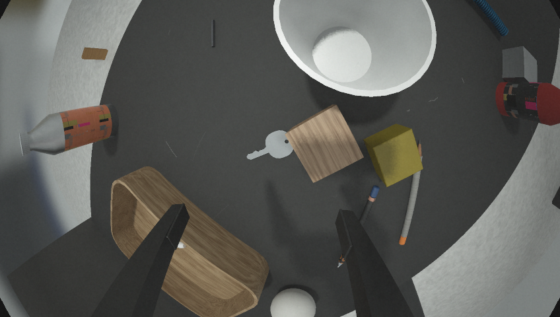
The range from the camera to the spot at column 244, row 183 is 21.8 centimetres.
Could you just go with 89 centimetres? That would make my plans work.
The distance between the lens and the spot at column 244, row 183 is 21.8 centimetres.
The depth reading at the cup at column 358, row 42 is 14.9 centimetres.
